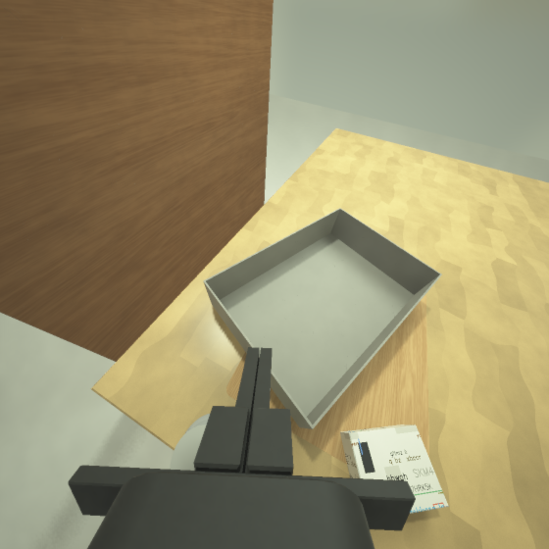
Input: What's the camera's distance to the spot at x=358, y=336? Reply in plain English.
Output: The depth is 11 inches.
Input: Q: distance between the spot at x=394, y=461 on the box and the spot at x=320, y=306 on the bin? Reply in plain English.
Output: approx 7 inches
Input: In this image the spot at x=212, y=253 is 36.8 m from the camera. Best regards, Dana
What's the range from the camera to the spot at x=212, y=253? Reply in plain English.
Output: 36.8 m can't be right. It looks like about 36.8 inches.
